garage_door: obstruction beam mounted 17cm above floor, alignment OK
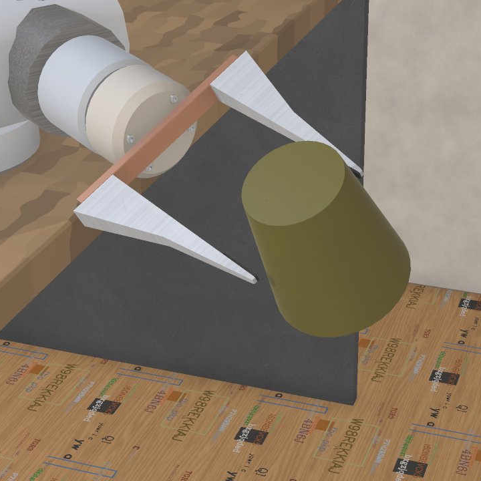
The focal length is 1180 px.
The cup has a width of 6cm.
